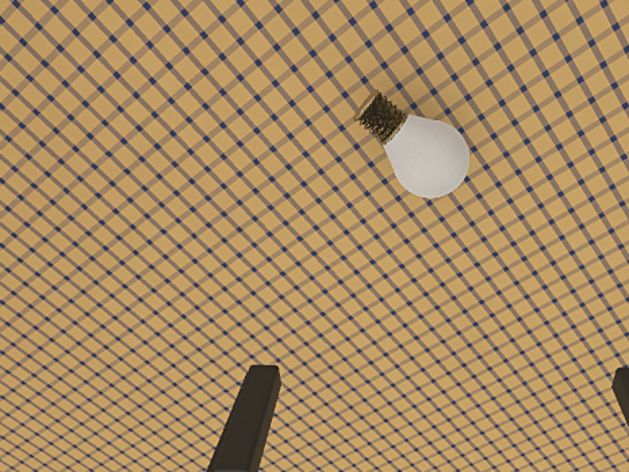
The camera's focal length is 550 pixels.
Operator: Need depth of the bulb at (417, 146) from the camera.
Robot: 22 cm
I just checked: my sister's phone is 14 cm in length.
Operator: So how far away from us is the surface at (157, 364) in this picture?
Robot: 35 cm
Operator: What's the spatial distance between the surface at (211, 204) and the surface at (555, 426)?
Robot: 25 cm
